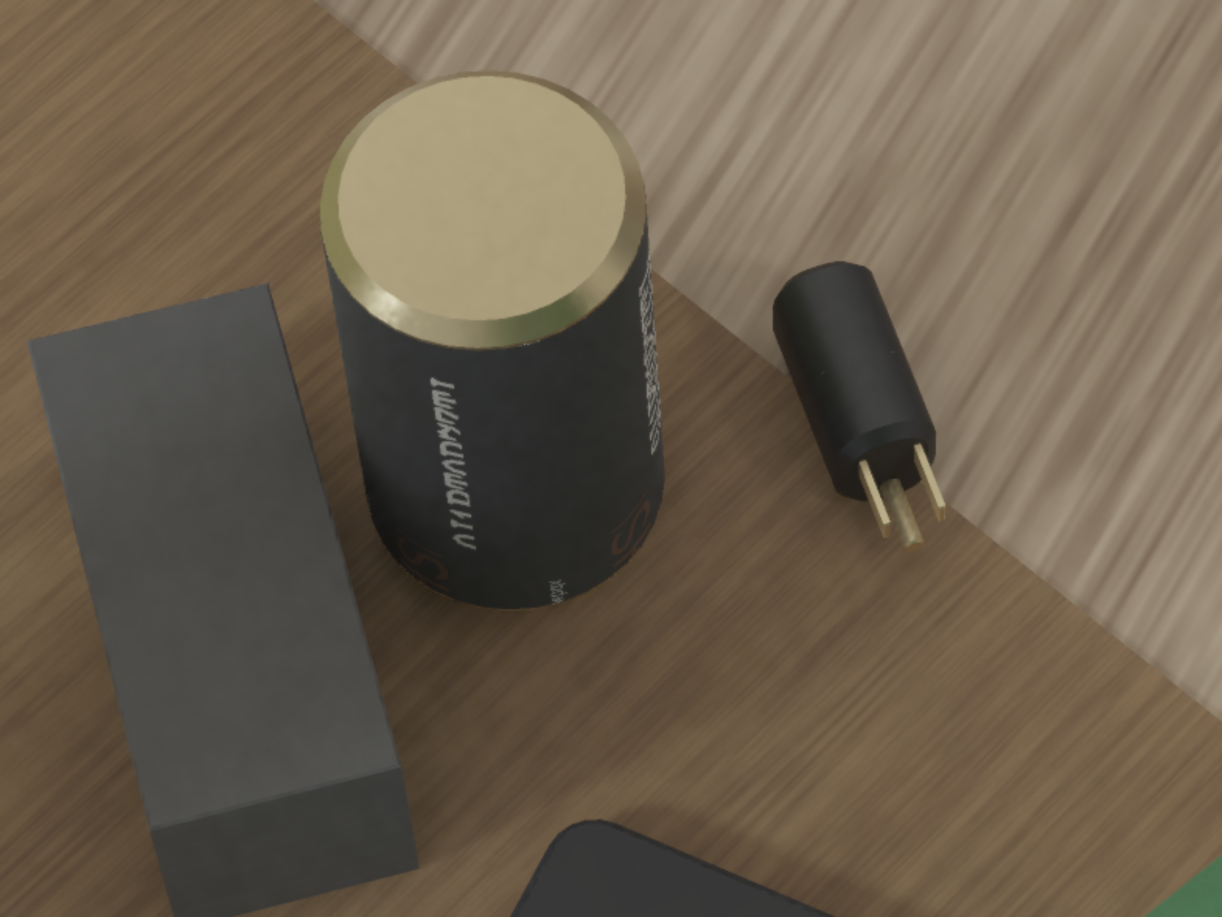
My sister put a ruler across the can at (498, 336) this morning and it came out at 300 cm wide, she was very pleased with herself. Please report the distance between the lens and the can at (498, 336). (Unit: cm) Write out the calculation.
300 cm can't be right, so I'll go by the picture.
Actual span ≈ 6.4 cm
Edges: (343, 351), (653, 330)
Span in pixels = √((653 - 343)² + (351 - 330)²) = 311 px
Focal length ≈ 5370 px
Depth = focal length · actual span / span in pixels = 5370 · 6.4 / 311 = 110.5 cm
